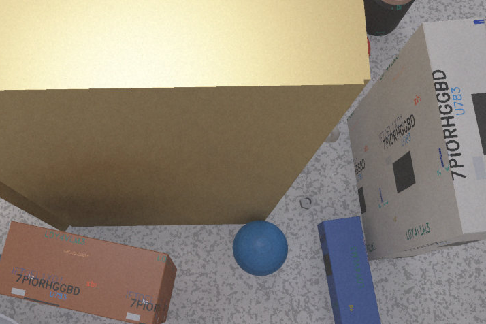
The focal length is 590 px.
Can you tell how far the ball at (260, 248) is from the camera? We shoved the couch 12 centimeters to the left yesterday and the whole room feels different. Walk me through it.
Physical size: about 6.4 cm
Edges: (233, 248), (287, 248)
Size in pixels = 287 - 233 = 54 px
Distance from the camera = focal length * physical size / size in pixels = 590 * 6.4 / 54 = 69.9 cm
